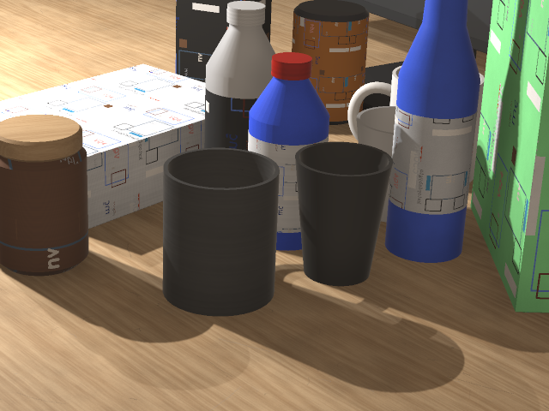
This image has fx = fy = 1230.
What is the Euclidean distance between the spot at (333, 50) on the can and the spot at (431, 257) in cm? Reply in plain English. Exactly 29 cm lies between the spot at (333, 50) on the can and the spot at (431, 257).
That's given as 29 cm.
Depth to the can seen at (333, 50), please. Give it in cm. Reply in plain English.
Depth: 106.9 cm.
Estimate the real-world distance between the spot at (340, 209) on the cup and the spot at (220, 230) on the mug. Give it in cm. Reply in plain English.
It comes to 8.5 cm.
